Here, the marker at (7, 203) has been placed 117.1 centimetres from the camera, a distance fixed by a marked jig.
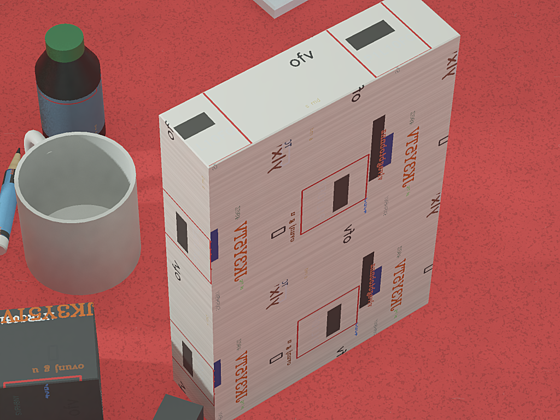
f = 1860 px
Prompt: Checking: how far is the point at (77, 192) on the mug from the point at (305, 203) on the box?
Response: ~24.1 centimetres.

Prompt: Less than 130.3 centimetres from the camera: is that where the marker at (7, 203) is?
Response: Yes.

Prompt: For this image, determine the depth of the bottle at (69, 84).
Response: ~116.4 centimetres.

